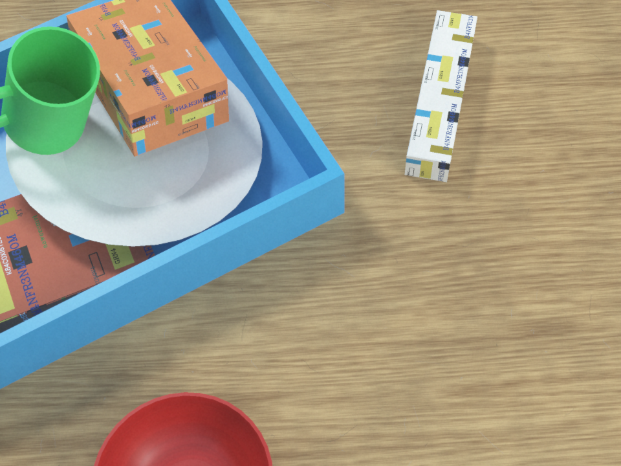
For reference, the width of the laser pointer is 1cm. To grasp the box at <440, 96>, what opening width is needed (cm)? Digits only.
4.2

